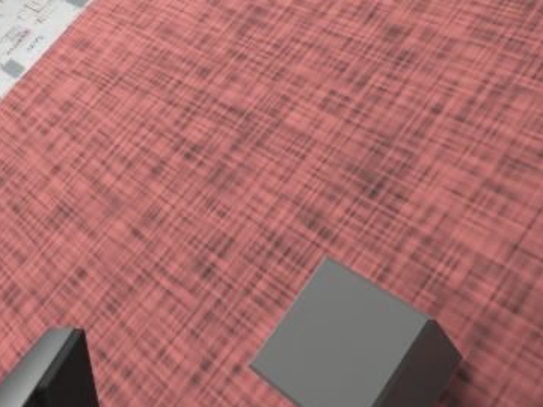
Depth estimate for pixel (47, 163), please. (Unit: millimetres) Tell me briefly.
The depth is 333 mm.
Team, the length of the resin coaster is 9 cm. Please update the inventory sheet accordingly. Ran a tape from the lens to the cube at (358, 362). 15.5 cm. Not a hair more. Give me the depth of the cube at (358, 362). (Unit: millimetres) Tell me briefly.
According to the information above, 155 mm.
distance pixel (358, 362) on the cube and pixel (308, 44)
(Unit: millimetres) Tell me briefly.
Straight line: 161 mm.
